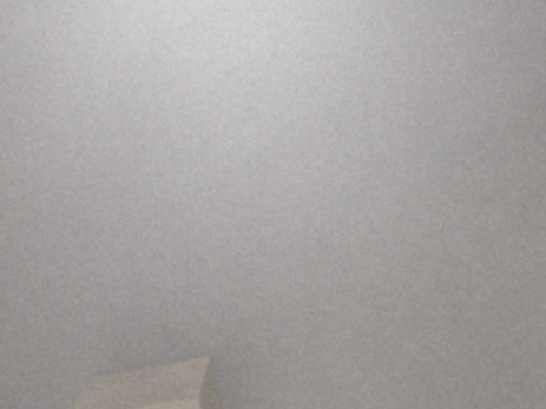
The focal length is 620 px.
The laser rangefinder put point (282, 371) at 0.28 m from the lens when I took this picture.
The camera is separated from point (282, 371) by 0.28 m.
